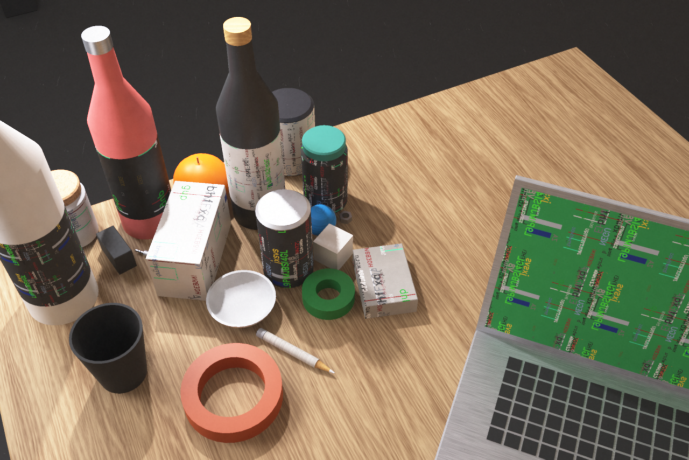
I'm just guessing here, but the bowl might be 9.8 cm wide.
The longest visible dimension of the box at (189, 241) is 15.2 cm.
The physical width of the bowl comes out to 8.5 cm.
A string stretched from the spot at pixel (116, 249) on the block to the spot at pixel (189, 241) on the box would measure 11.4 cm.
